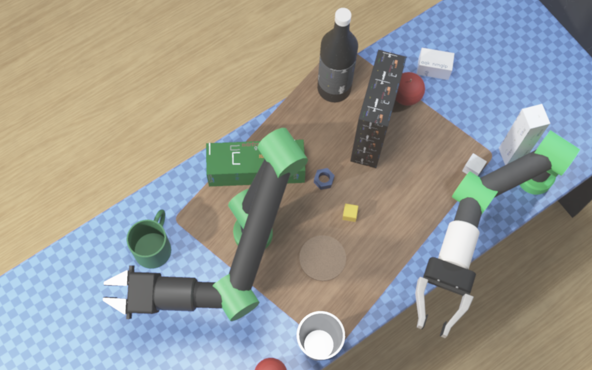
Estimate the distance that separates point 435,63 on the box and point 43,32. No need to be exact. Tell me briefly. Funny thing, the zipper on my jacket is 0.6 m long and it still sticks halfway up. Looks like 1.3 m.
